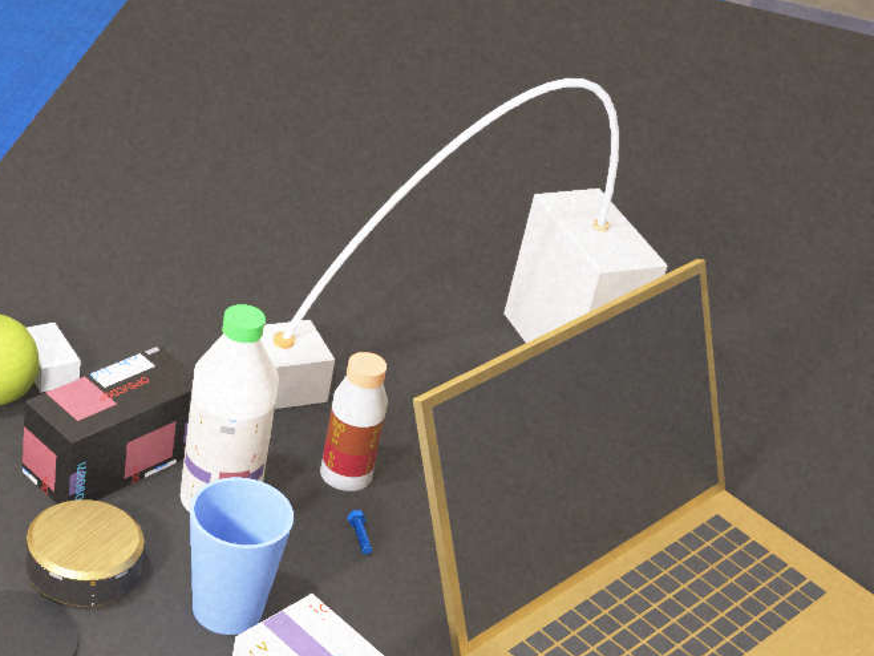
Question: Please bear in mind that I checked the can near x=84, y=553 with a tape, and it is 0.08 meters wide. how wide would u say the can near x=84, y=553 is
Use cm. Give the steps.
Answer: Physical size = 8.0 cm (given)
So the width is 8.0 cm.
